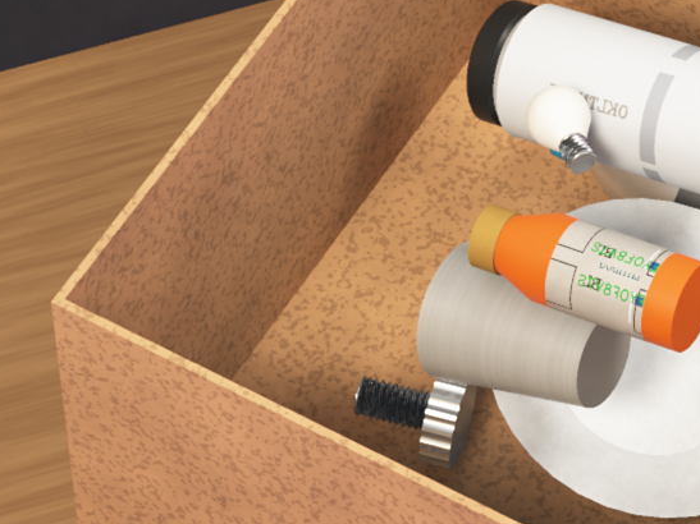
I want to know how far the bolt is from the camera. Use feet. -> 7
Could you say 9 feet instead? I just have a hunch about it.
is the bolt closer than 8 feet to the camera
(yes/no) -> yes
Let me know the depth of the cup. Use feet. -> 7
